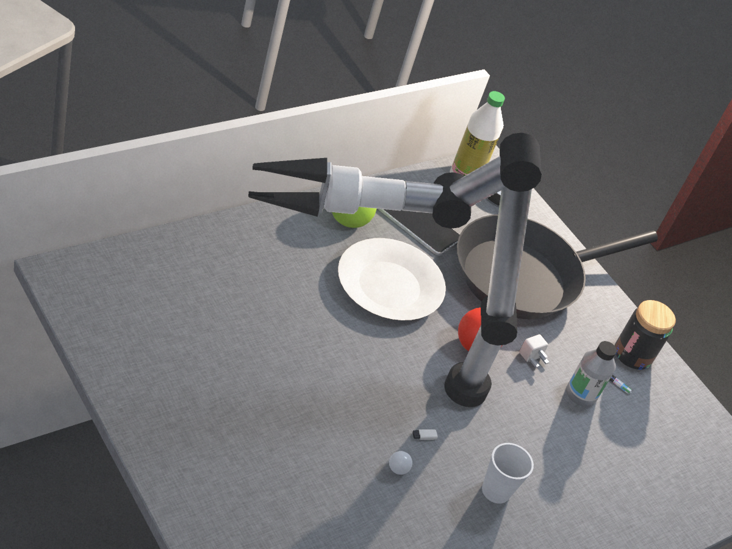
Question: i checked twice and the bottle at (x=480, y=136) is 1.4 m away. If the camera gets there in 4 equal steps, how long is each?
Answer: That comes to 0.35 m.

